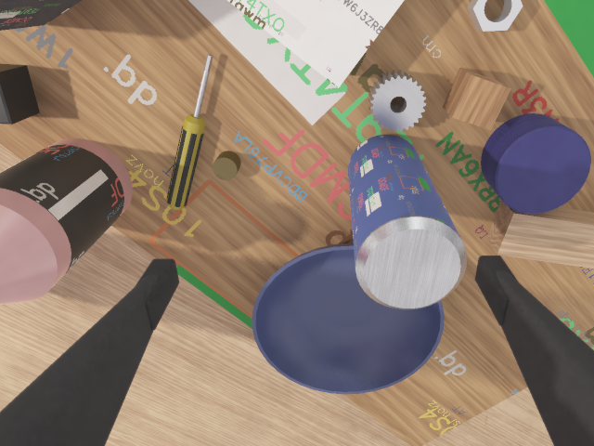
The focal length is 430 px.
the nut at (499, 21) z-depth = 25.2 cm
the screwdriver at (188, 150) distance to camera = 30.7 cm
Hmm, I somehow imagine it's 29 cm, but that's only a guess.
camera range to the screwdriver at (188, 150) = 30.7 cm
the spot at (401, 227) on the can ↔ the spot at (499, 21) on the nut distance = 15.8 cm
